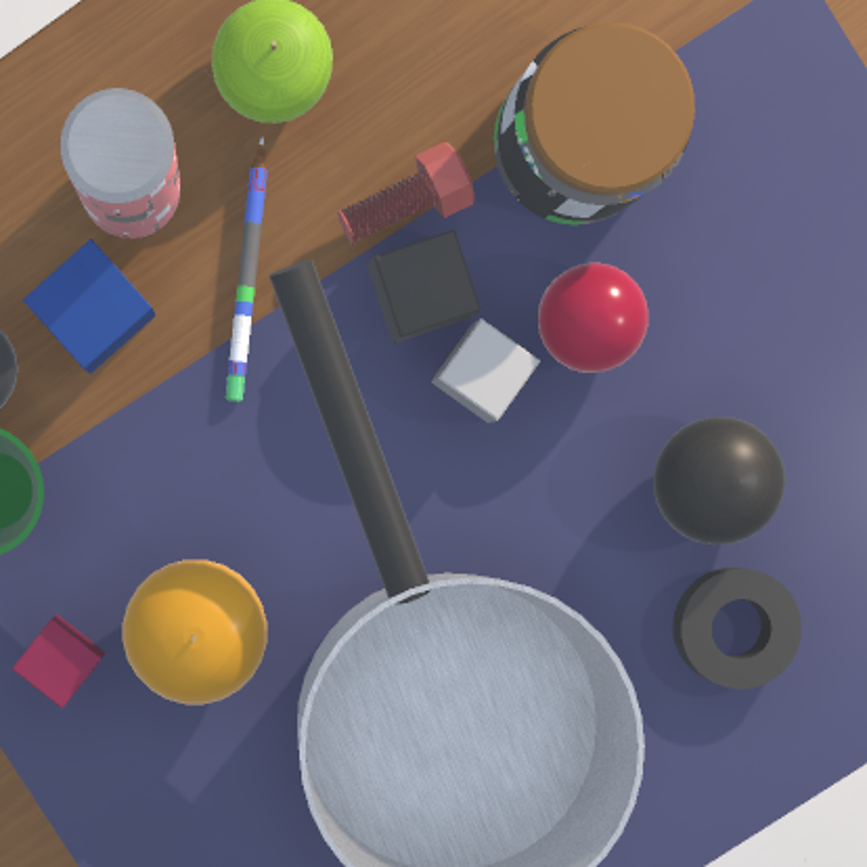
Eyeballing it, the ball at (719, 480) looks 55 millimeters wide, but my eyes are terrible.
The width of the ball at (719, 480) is 64 millimeters.
